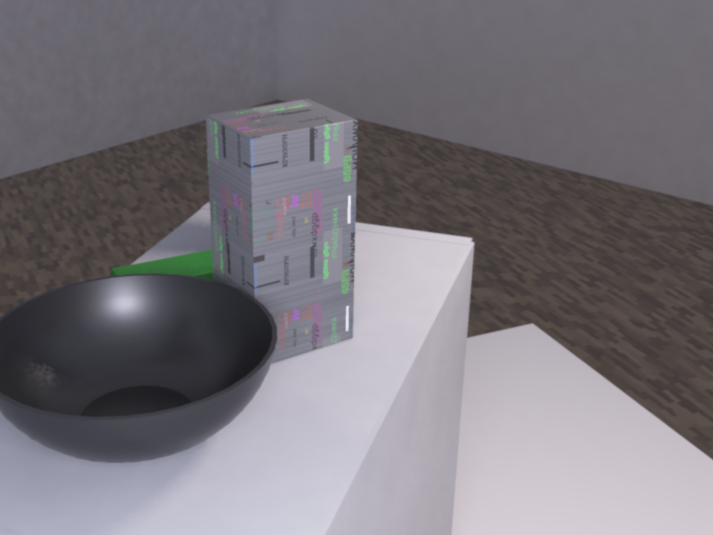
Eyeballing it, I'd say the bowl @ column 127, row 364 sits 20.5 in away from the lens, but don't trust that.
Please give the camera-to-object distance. Roughly 25.3 in.
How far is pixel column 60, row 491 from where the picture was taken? Roughly 21.1 in.
